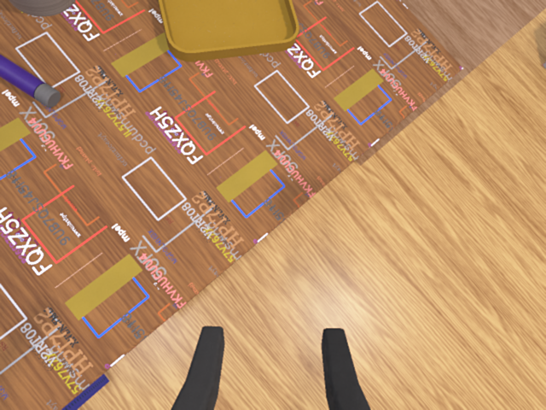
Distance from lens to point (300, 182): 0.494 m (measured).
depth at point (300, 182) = 0.494 m
